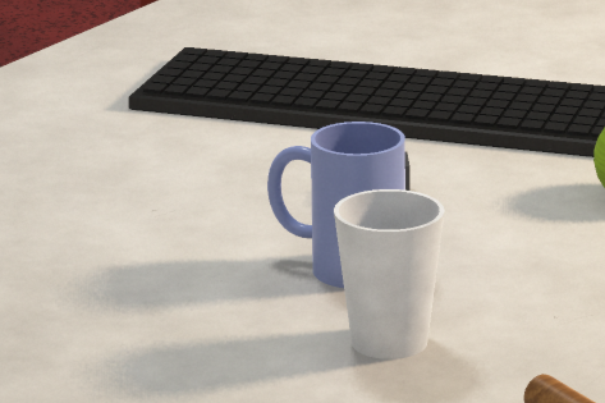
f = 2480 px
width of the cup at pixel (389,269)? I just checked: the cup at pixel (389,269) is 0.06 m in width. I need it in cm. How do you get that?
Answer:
Real span = 6.0 cm (your figure)
No estimate is needed, so the answer is 6.0 cm.
